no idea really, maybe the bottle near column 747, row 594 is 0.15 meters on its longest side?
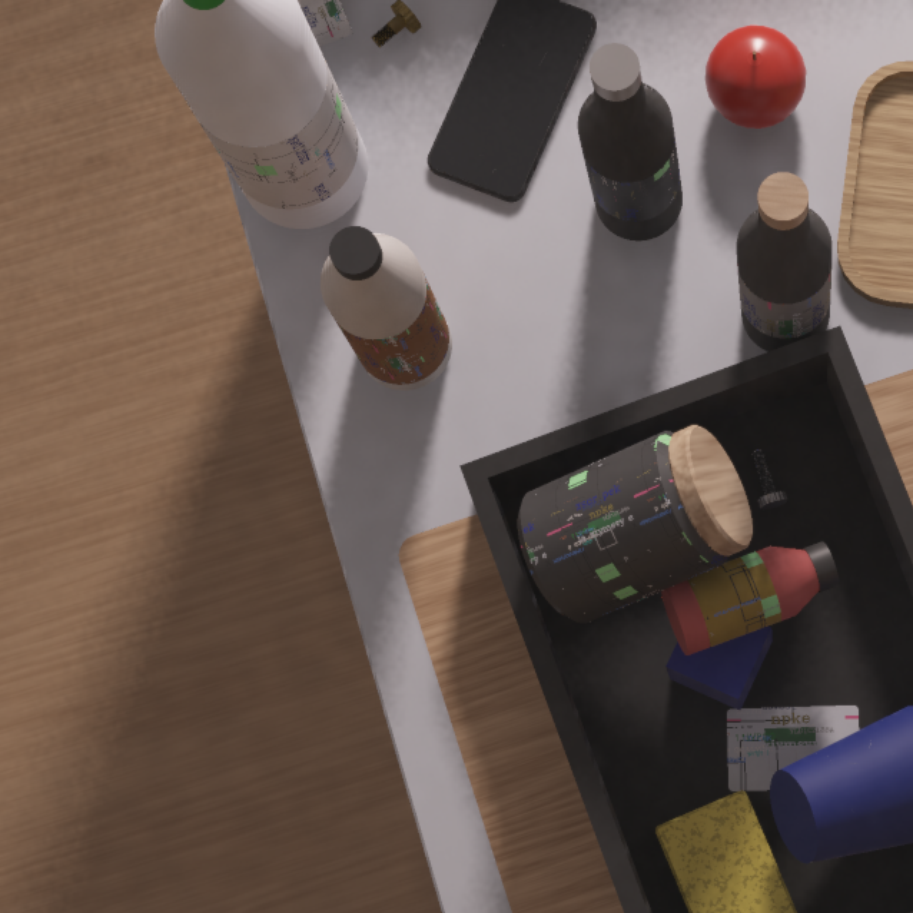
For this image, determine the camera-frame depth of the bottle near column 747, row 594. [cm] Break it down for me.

Real size ≈ 11.1 cm
Edges: (670, 622), (833, 561)
Size in pixels = √((833 - 670)² + (622 - 561)²) = 174 px
Focal length ≈ 2560 px
Depth = focal length × real size / size in pixels = 2560 × 11.1 / 174 = 163.3 cm
